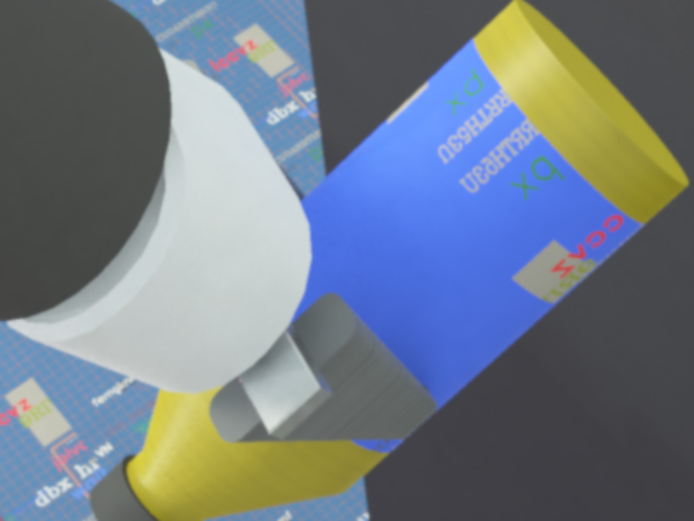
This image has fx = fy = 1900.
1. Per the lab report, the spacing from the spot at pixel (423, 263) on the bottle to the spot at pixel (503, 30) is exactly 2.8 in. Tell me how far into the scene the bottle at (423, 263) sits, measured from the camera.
About 21.3 in.
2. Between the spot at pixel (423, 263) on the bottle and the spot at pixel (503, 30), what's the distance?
2.8 in.
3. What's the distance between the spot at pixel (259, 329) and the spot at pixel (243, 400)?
About 1.1 in.
